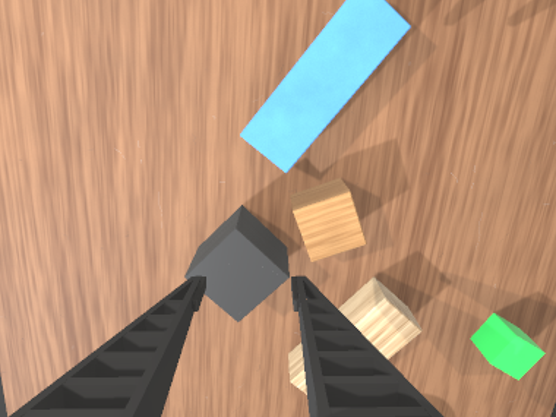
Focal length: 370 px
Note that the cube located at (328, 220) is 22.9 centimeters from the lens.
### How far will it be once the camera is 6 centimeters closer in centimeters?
16.9

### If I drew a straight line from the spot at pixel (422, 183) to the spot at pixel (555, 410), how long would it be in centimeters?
140.2

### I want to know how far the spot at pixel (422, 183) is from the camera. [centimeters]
26.1

